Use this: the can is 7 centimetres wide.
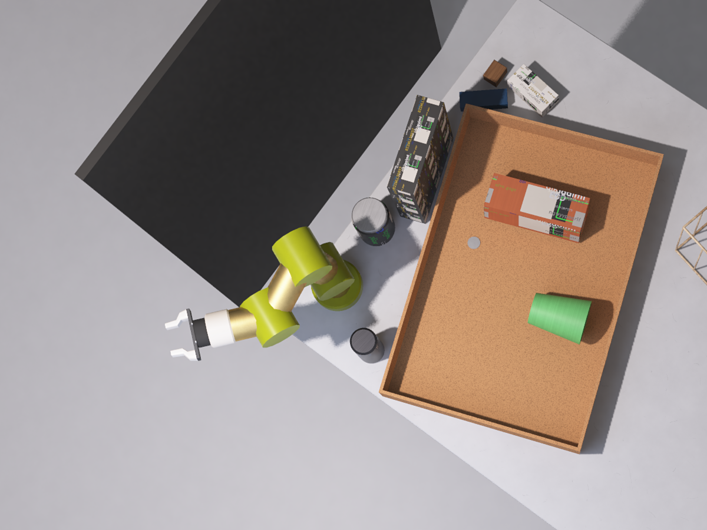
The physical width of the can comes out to 7 centimetres.
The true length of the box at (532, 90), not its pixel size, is 14 centimetres.
